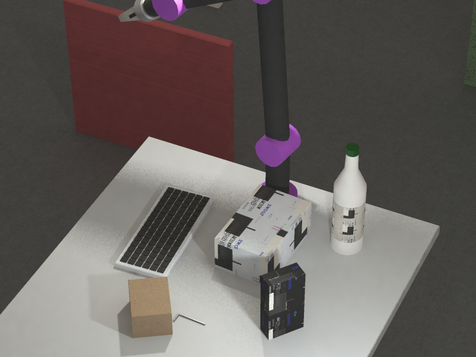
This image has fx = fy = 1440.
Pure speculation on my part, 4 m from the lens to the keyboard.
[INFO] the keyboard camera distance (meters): 3.4
